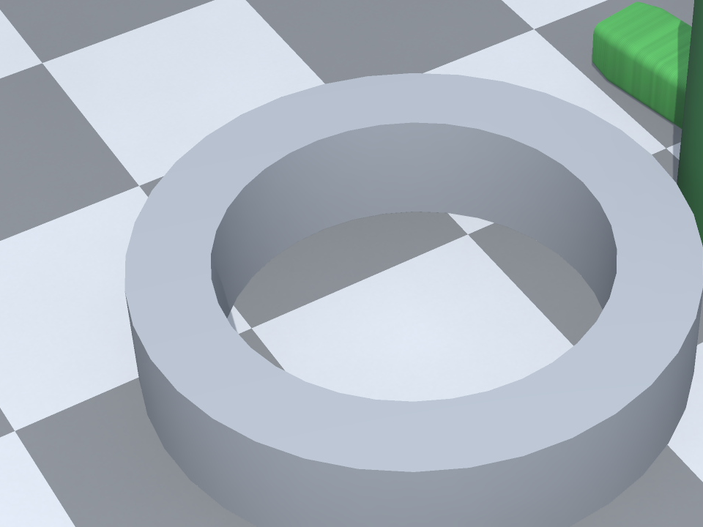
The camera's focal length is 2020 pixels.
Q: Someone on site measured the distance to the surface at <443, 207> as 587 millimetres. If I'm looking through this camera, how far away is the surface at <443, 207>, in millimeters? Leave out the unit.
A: 587
